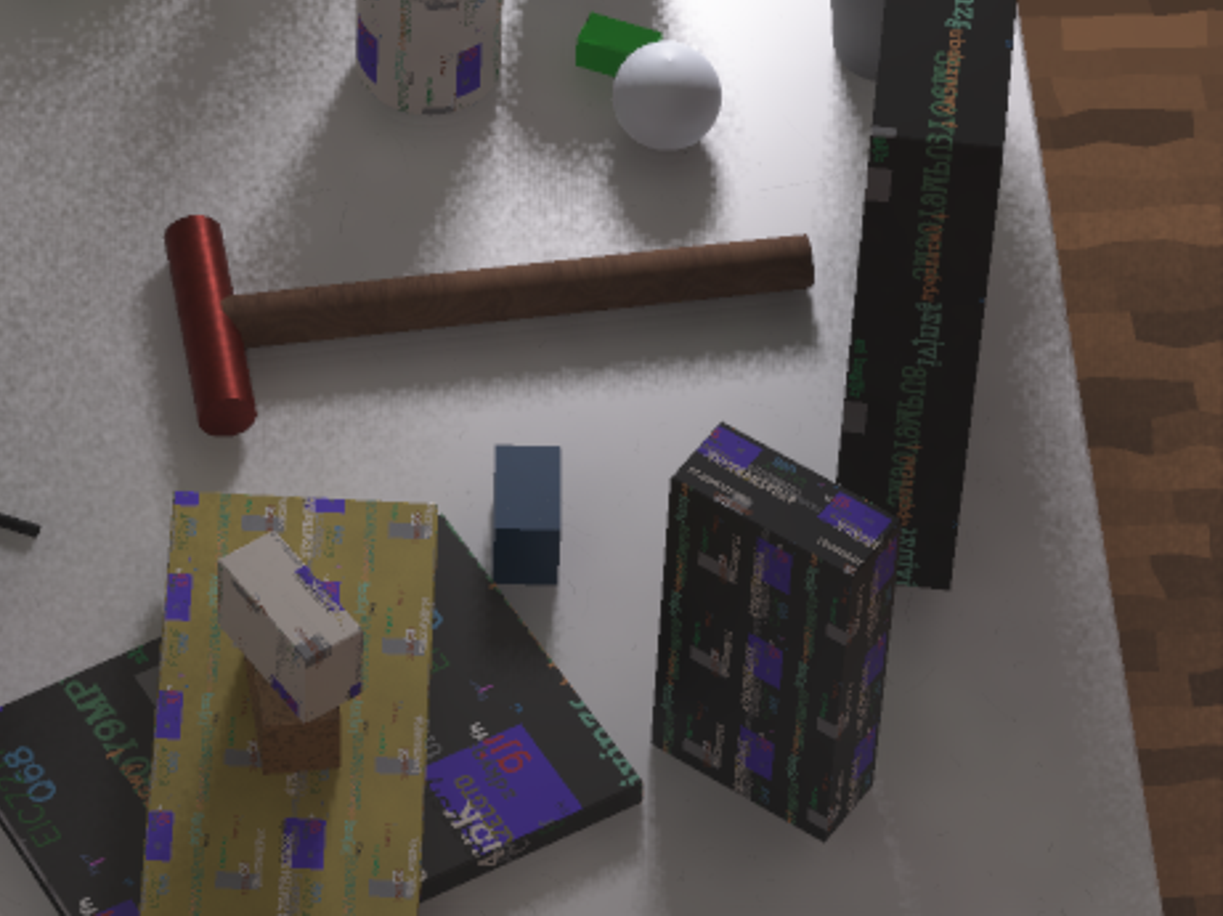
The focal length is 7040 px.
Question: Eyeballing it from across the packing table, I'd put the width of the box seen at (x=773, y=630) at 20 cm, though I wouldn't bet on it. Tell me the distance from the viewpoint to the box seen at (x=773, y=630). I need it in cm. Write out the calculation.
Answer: Real size ≈ 9.7 cm
Opposite edges: (662, 619), (886, 644)
Size in the image = sqrt((886 - 662)^2 + (644 - 619)^2) = 225 px
Distance = focal length * real size / size in the image = 7040 * 9.7 / 225 = 303.5 cm
